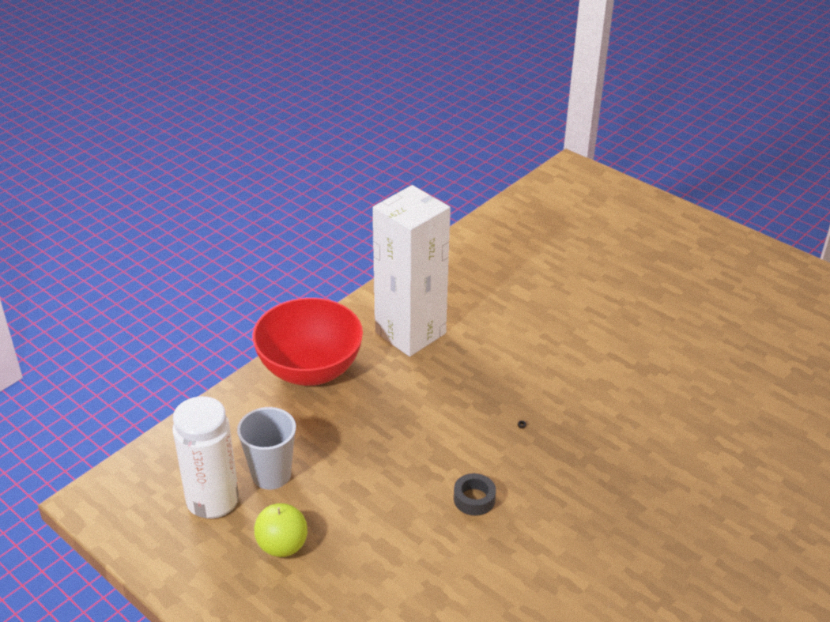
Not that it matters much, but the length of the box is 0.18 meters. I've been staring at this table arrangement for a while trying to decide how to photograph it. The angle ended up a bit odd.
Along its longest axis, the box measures 0.18 meters.
